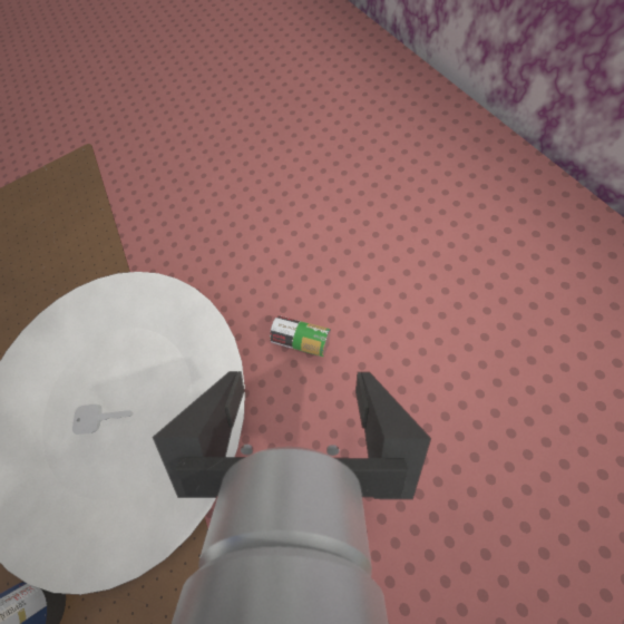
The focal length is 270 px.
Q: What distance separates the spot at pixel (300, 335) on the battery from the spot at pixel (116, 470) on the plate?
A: 0.204 metres
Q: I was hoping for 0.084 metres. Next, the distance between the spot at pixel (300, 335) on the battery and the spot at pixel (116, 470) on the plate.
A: 0.204 metres
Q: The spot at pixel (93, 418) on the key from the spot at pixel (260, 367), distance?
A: 0.164 metres
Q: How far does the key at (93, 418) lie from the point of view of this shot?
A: 0.257 metres
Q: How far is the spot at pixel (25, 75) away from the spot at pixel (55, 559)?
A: 0.703 metres
